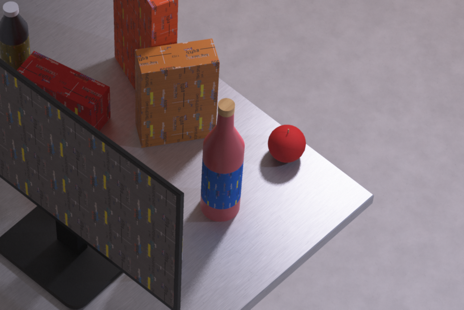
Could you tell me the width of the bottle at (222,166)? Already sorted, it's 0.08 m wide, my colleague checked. 0.08 m
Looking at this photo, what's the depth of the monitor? around 2.84 m
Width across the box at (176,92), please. around 0.17 m
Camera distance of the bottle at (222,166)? around 2.97 m
